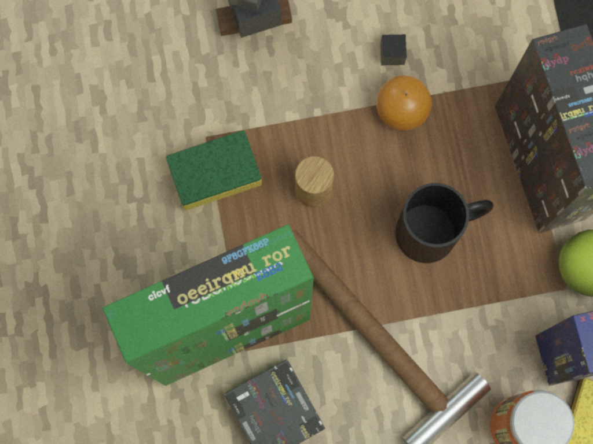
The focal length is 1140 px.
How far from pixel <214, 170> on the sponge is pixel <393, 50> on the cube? 25.5 centimetres.
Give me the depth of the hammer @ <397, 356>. 126.7 centimetres.
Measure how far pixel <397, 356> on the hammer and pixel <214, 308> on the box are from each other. 33.7 centimetres.
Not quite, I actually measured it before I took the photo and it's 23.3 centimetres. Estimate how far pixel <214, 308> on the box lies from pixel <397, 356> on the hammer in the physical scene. 23.3 centimetres.
